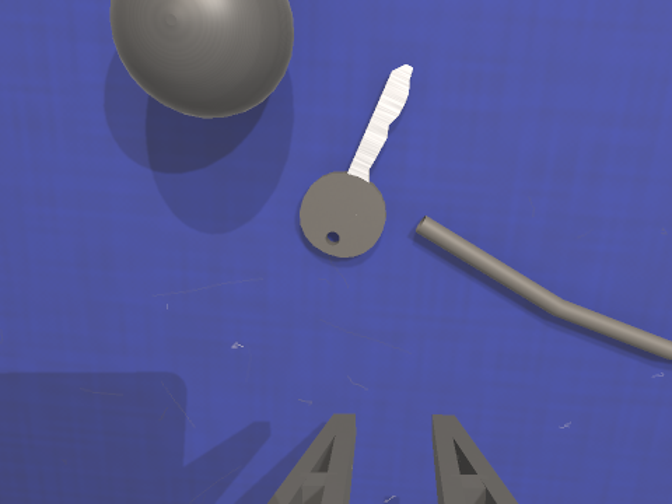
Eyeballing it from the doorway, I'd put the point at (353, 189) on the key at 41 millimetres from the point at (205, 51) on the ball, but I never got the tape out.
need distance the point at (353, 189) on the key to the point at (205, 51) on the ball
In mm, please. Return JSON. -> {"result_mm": 55}
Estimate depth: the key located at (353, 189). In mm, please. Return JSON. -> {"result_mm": 155}
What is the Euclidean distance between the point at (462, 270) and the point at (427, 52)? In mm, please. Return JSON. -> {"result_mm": 61}
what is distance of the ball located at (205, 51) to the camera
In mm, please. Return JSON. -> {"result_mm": 116}
